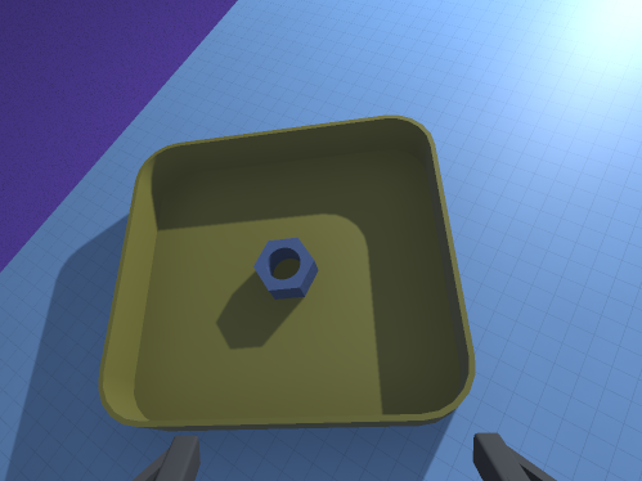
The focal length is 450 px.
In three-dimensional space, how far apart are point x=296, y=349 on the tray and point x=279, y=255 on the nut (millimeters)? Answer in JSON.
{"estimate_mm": 69}
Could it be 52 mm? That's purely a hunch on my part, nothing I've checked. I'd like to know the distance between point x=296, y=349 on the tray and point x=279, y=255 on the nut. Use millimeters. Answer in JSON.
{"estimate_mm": 69}
